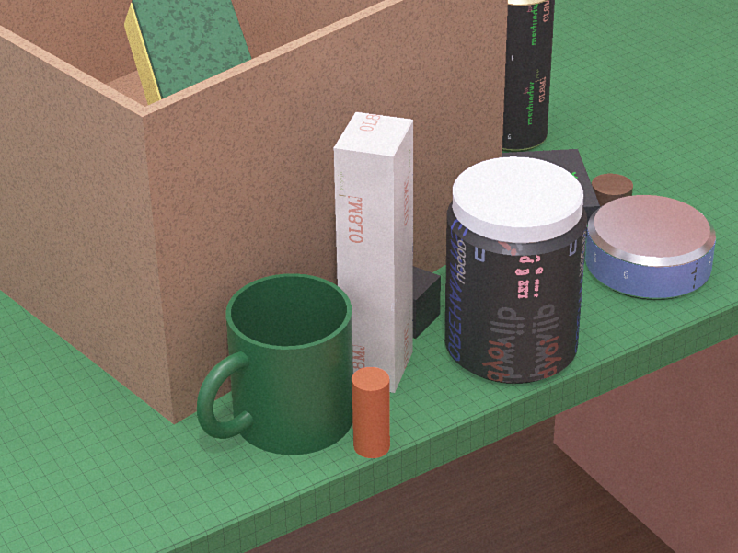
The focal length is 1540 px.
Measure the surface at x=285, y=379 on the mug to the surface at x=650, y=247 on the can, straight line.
29 cm.
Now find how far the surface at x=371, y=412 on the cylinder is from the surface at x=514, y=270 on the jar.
12.1 cm.
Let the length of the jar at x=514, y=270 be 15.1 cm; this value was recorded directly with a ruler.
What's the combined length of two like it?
30.2 cm.
